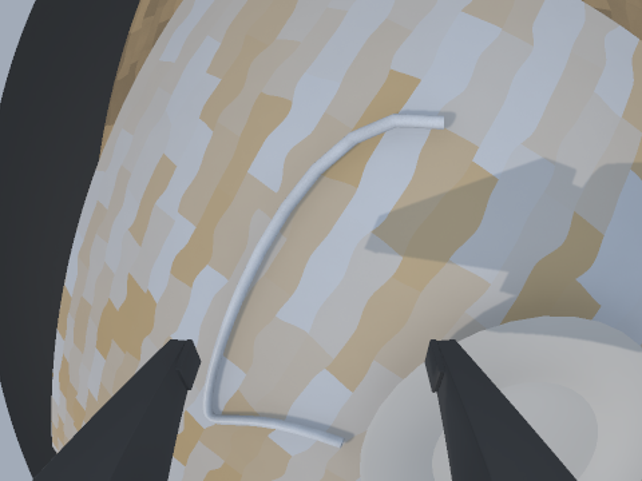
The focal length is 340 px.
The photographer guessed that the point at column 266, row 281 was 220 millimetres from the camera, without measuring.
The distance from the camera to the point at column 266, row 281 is 170 millimetres.
